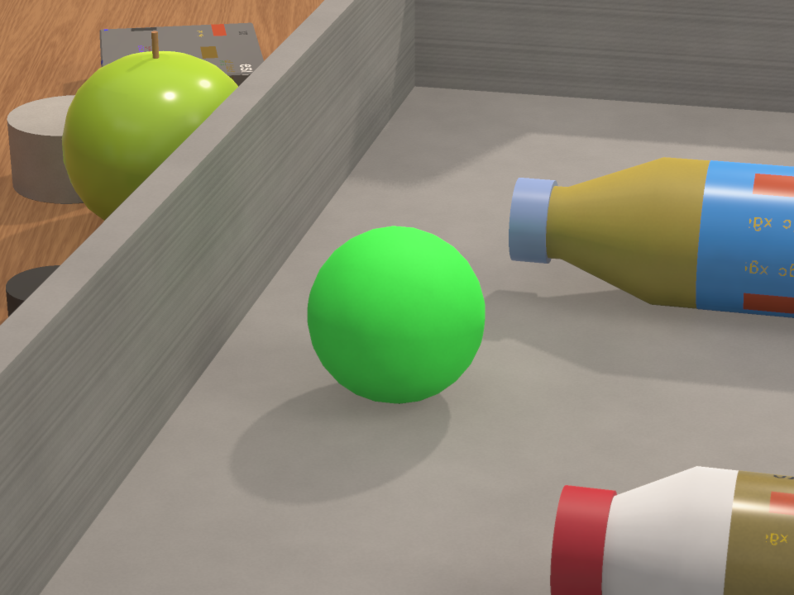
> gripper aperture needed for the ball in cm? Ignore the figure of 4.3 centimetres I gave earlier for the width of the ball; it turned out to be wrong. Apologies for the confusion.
Approximately 5.6 centimetres.
